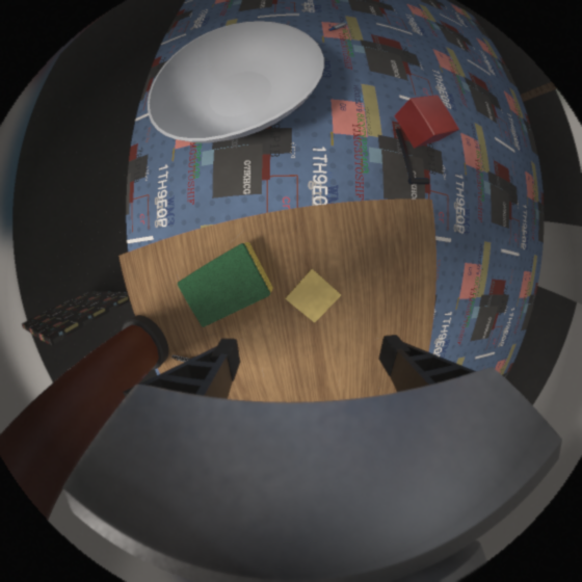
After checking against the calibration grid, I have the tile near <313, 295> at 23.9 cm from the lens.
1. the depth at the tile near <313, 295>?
23.9 cm.
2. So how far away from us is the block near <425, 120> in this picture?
13.3 cm.
